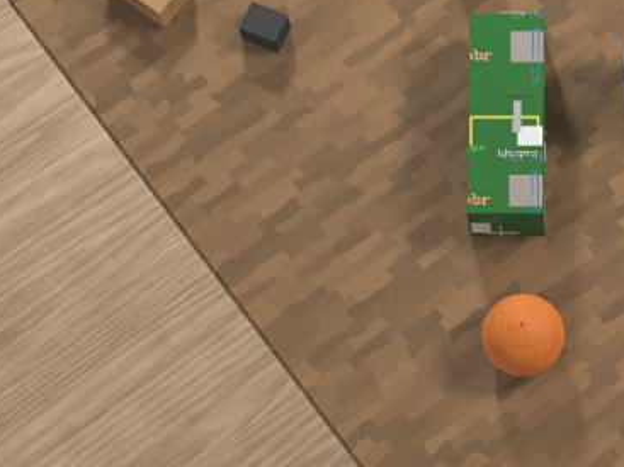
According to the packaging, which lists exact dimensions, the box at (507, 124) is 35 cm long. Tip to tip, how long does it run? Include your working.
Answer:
Physical size = 35.0 cm (your figure)
Answer: 35.0 cm
